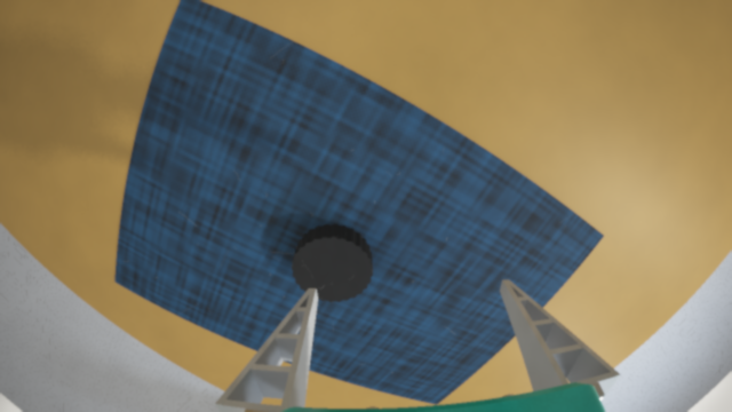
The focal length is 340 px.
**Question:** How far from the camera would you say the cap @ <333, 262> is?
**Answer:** 20.7 cm

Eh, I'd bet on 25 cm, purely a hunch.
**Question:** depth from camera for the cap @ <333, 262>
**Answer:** 20.7 cm

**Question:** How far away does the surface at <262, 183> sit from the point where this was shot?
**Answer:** 20 cm

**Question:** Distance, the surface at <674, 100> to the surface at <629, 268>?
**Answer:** 15.1 cm

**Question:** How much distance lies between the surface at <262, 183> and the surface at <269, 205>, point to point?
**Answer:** 1.5 cm

